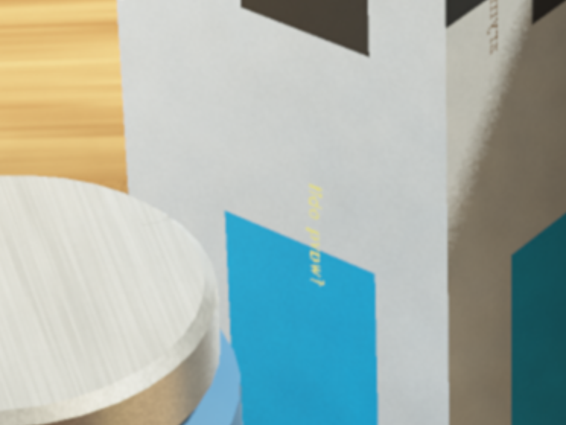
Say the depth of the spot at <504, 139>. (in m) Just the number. 0.713
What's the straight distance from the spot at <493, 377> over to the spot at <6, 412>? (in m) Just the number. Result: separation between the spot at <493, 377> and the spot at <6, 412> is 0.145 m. 0.145
